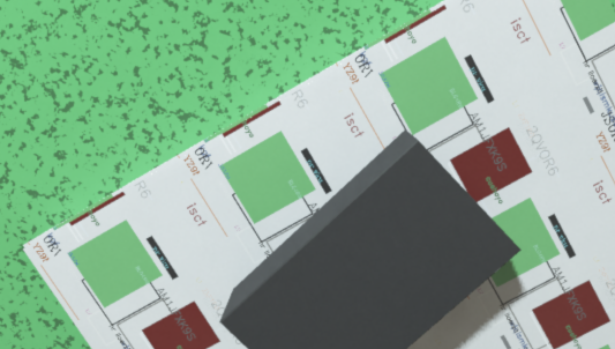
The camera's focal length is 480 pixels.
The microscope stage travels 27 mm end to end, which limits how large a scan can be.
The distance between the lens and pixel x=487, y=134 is 142 mm.
